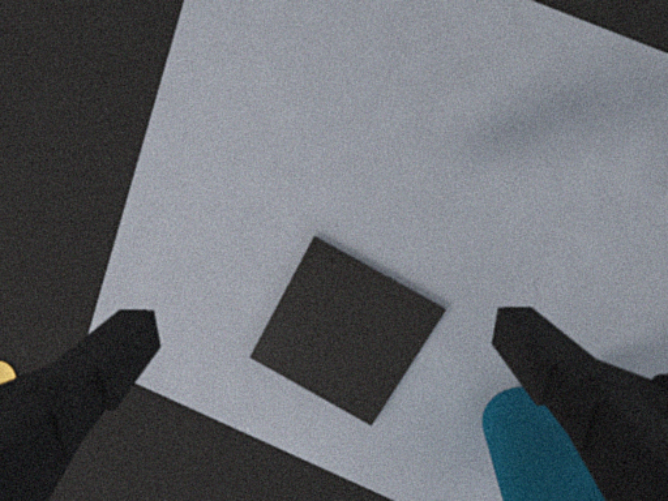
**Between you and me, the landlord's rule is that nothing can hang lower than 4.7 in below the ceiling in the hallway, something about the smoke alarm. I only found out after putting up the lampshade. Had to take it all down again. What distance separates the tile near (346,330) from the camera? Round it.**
Roughly 9 in.

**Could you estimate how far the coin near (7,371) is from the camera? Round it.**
Roughly 10 in.

